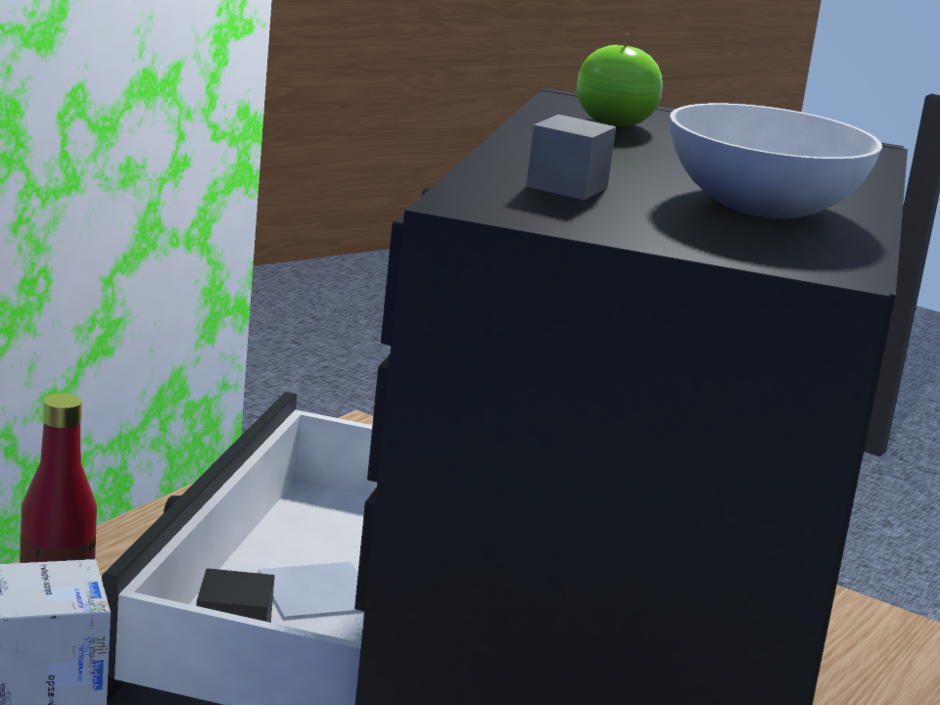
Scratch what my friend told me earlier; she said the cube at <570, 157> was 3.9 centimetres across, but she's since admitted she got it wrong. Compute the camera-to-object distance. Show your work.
True span ≈ 5.4 cm
Opposite edges: (531, 151), (610, 162)
Apparent span = √((610 − 531)² + (162 − 151)²) = 80 px
Focal length ≈ 1800 px
Distance from the camera = focal length × true span ÷ apparent span = 1800 × 5.4 ÷ 80 = 121.5 cm
